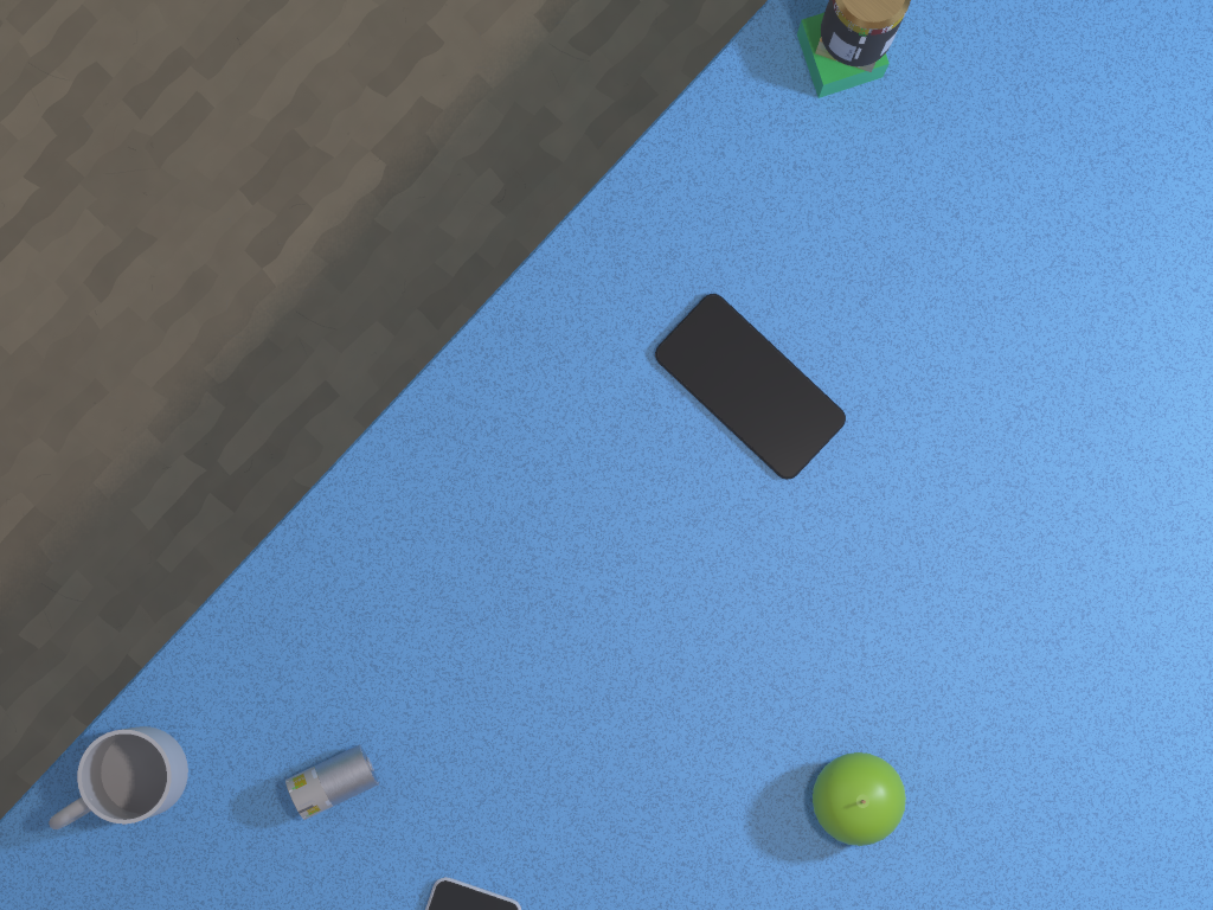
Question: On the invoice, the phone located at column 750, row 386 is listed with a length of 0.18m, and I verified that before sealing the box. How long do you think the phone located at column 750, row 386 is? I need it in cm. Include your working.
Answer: True span = 18.0 cm (as stated)
There's nothing to calculate: the length is 18.0 cm.
